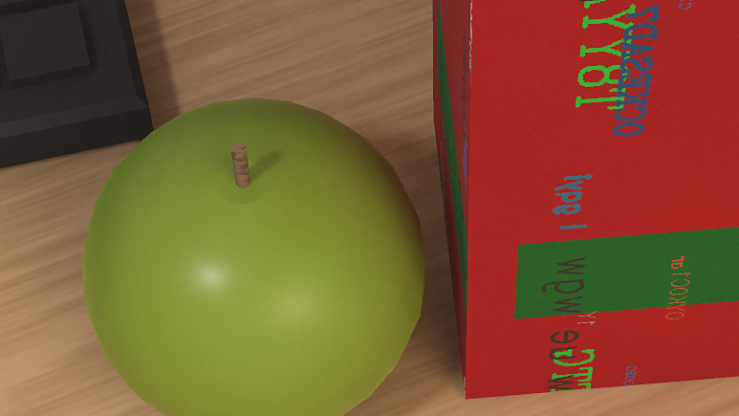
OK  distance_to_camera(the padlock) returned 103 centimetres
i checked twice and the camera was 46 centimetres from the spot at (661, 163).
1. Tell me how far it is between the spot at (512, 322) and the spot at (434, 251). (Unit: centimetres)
around 5.9 cm
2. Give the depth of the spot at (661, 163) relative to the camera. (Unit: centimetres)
46 cm
